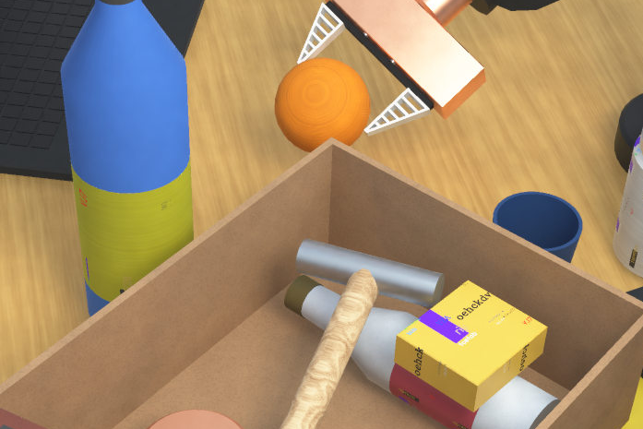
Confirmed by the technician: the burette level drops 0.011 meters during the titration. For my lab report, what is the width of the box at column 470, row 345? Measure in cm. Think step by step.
Distance ≈ 108.4 cm
Edge pixels: (423, 314), (517, 374)
Apparent span = sqrt((517 - 423)^2 + (374 - 314)^2) = 112 px
Focal length ≈ 1480 px
Actual span = distance * apparent span / focal length = 108.4 * 112 / 1480 = 8.2 cm
